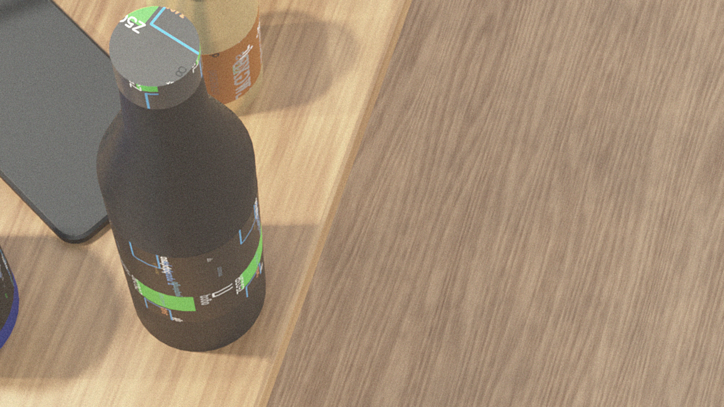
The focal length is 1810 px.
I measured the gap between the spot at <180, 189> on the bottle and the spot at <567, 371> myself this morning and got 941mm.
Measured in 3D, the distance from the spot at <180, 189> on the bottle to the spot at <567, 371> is 941mm.
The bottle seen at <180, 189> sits 623mm from the camera.
